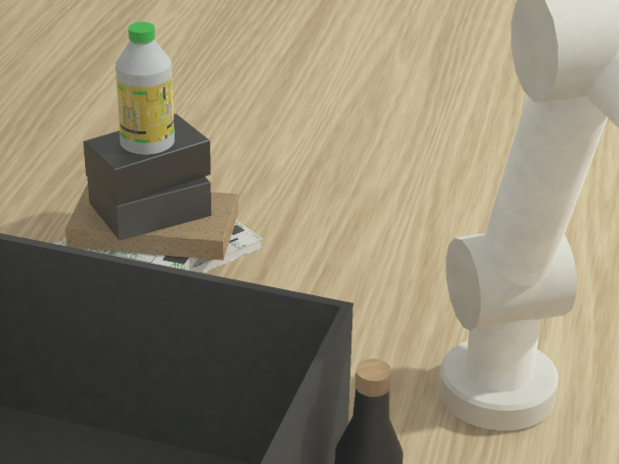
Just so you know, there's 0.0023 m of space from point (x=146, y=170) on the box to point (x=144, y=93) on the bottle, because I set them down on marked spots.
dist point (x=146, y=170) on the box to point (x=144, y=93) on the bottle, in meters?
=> I think there's been a mix-up: it looks like 0.09 m, not 0.0023 m.
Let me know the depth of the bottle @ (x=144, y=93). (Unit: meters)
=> About 1.61 m.
